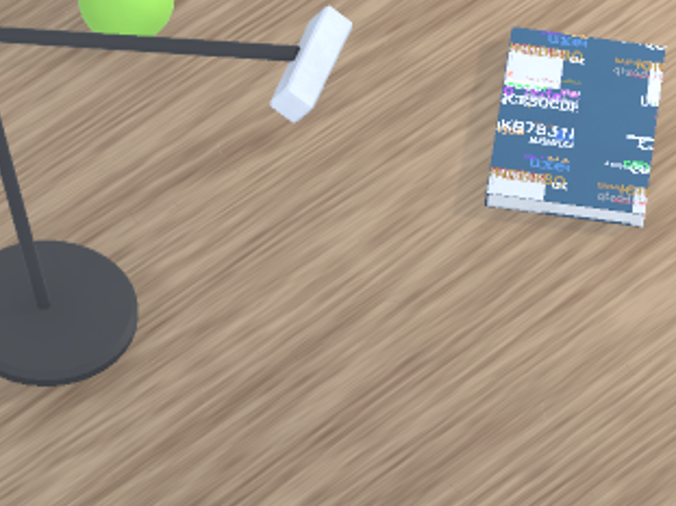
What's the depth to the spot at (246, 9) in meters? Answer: 3.74 metres
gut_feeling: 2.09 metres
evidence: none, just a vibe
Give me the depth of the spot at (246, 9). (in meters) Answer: 3.74 metres
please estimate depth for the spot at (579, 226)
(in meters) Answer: 3.6 metres
